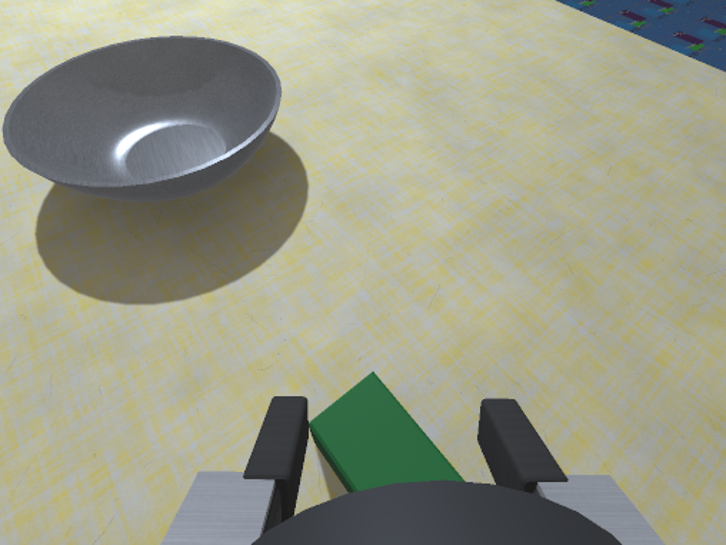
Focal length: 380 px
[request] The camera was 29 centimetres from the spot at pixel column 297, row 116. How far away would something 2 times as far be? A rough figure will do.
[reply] 58 centimetres
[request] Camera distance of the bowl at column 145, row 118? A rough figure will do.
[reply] Approx. 27 centimetres
